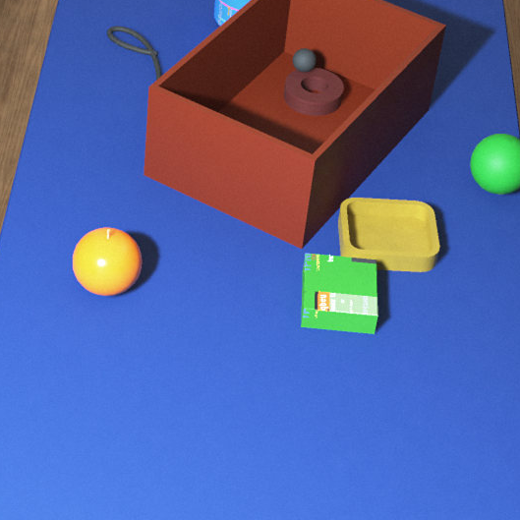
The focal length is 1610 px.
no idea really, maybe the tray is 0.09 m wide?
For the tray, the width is 0.1 m.
